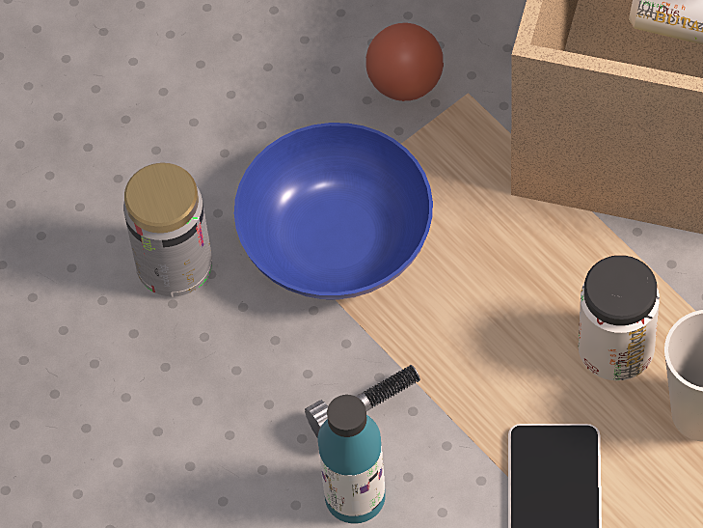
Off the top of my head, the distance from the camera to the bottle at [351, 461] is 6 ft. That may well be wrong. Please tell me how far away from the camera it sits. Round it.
I'd estimate 8 ft.
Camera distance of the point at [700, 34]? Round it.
Estimated at 8 ft.
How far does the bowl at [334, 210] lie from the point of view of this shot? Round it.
Roughly 9 ft.
